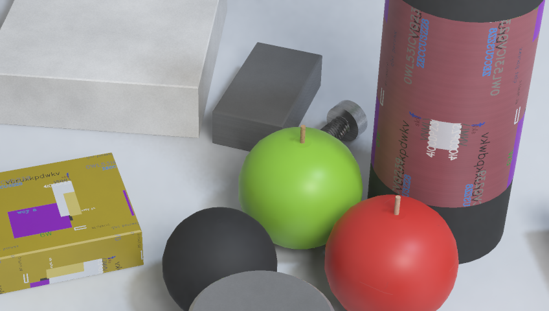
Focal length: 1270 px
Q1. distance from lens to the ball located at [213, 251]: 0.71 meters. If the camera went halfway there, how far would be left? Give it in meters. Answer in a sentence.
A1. Going by the figure you gave, it's 0.355 meters.

